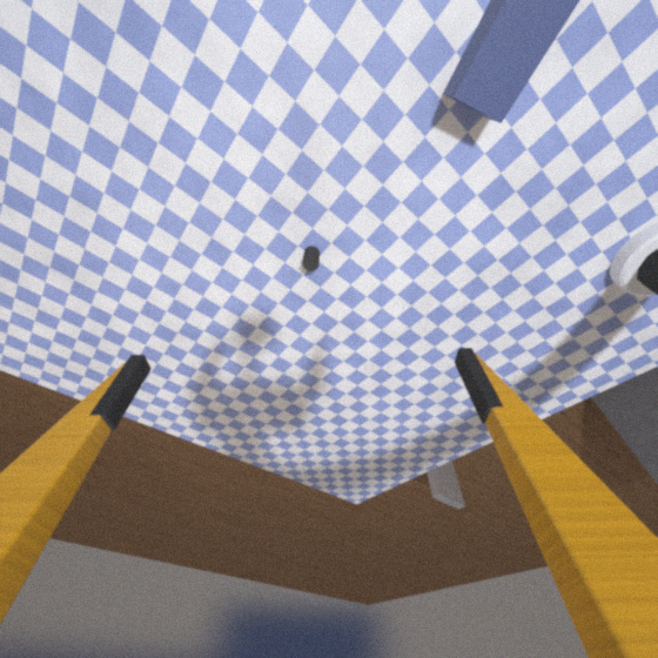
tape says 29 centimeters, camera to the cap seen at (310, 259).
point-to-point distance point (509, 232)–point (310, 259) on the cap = 18.5 centimeters.
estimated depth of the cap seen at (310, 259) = 29 centimeters.
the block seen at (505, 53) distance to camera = 19.2 centimeters.
